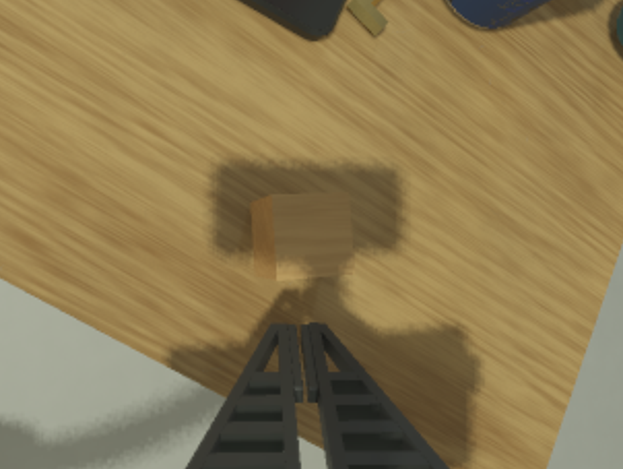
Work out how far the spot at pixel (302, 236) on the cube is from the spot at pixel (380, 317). My estimate is 62 millimetres.
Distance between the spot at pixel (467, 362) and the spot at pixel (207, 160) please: roughly 142 millimetres
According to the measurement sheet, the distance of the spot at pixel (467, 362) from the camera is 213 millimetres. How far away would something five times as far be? That would be 1065 millimetres.
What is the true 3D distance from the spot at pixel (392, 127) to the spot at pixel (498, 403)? 130 millimetres
